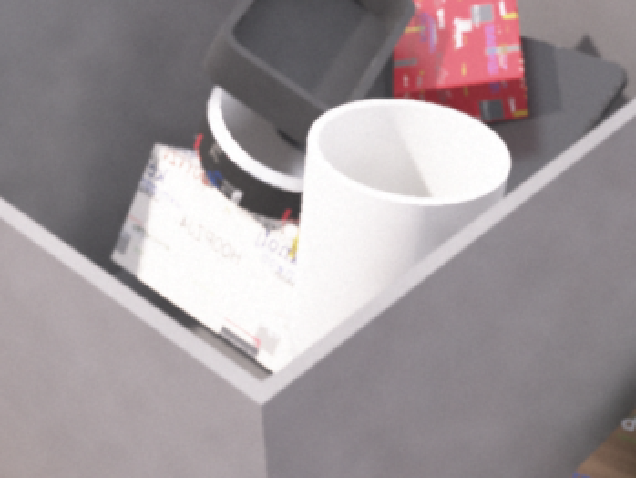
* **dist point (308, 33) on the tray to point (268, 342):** 159 millimetres.
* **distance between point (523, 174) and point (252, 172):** 140 millimetres.
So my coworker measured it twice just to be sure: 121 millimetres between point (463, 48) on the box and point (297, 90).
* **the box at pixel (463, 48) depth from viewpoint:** 640 millimetres.
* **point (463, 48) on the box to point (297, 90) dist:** 121 millimetres.
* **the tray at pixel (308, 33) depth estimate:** 620 millimetres.
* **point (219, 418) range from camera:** 395 millimetres.
